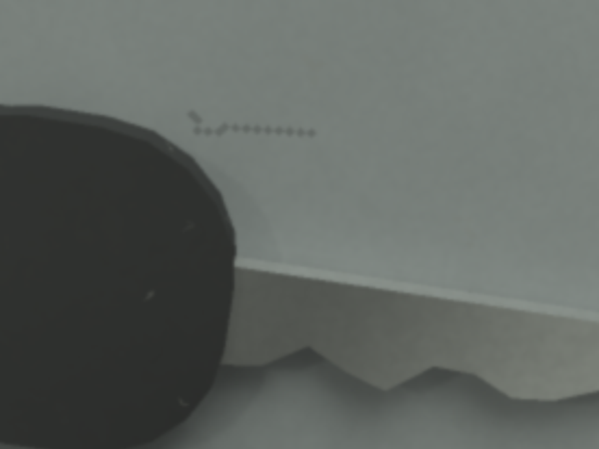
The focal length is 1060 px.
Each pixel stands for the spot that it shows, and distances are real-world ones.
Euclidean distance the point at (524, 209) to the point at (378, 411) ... 21 millimetres
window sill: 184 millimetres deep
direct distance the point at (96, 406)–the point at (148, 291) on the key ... 11 millimetres
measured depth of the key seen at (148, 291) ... 80 millimetres
